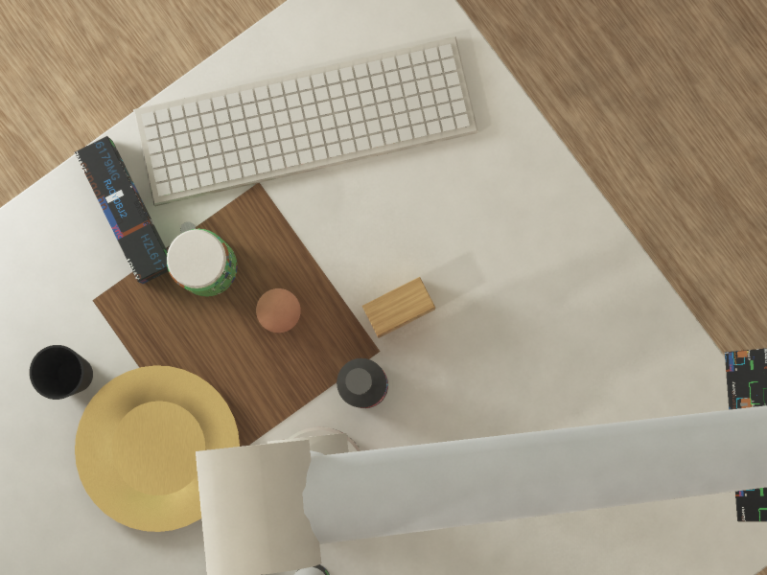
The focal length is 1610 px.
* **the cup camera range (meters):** 2.1
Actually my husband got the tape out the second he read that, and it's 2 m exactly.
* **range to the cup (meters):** 2
